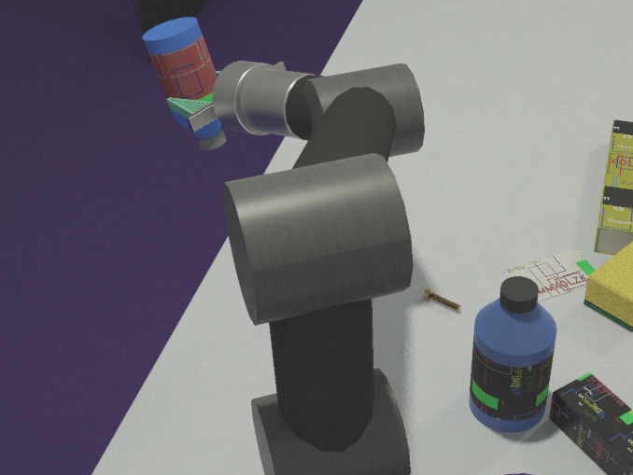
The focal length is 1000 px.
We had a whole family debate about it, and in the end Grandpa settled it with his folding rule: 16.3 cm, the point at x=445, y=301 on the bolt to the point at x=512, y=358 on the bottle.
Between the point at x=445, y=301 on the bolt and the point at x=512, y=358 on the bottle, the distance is 16.3 cm.
